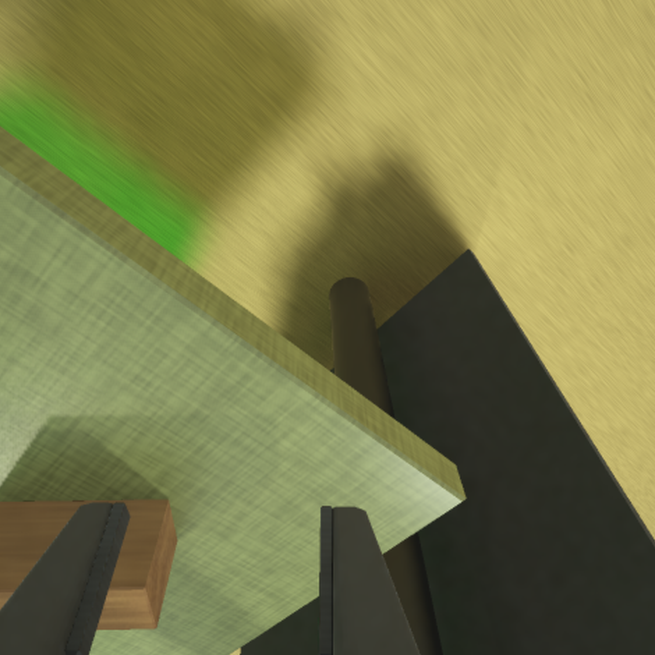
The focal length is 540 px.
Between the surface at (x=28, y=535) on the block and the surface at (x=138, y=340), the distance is 124 millimetres.
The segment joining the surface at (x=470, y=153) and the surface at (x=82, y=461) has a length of 961 millimetres.
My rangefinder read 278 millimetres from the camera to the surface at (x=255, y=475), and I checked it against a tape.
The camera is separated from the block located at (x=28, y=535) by 263 millimetres.
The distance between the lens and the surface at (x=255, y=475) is 278 millimetres.
